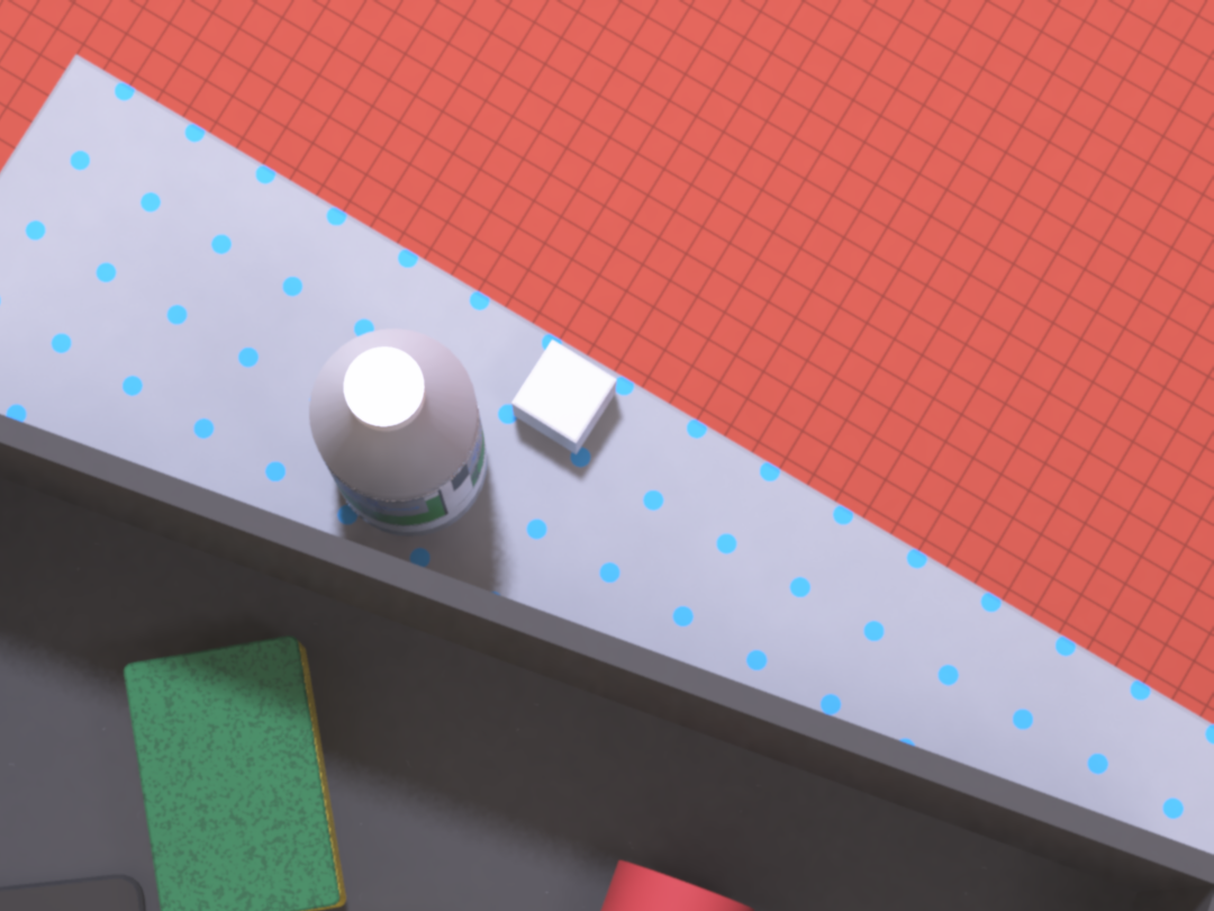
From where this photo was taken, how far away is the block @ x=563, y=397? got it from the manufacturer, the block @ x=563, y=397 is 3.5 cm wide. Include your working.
Actual size = 3.5 cm (as stated)
Edge pixels: (530, 375), (598, 418)
Size in the image = √((598 - 530)² + (418 - 375)²) = 80 px
Focal length ≈ 3070 px
Depth = focal length × actual size / size in the image = 3070 × 3.5 / 80 = 134.3 cm
